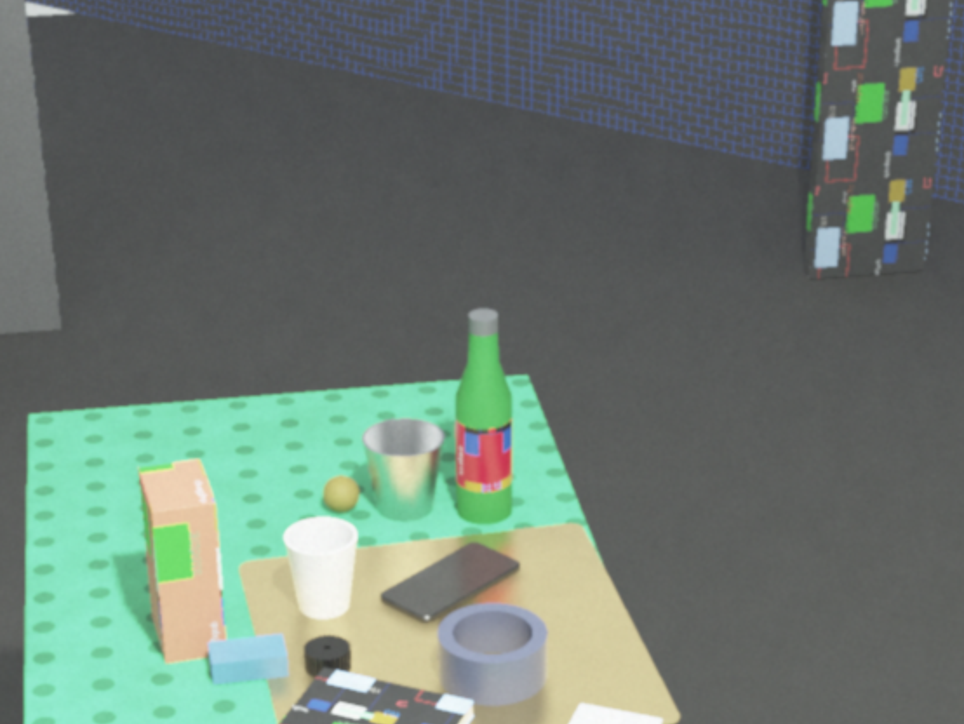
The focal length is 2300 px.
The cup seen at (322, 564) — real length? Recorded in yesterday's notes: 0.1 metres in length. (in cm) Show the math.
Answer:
Physical size = 10.0 cm (as stated)
No estimate is needed, so the answer is 10.0 cm.
